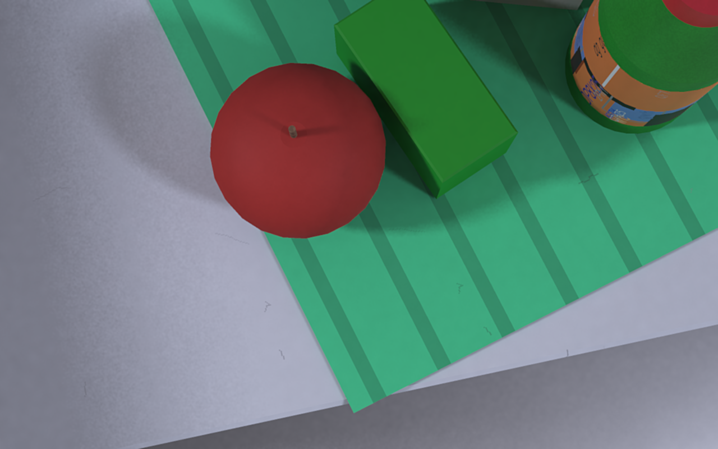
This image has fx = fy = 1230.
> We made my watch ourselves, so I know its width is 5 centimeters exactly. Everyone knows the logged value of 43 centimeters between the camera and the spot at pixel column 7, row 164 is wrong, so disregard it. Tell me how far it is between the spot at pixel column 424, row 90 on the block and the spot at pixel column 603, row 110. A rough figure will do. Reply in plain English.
Straight-line distance, the spot at pixel column 424, row 90 on the block to the spot at pixel column 603, row 110: 7 centimeters.
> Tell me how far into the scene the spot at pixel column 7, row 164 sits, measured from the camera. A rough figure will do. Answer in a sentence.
The spot at pixel column 7, row 164 is at a depth of 50 centimeters.
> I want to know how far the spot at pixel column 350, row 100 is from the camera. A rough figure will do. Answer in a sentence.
The camera is separated from the spot at pixel column 350, row 100 by 45 centimeters.
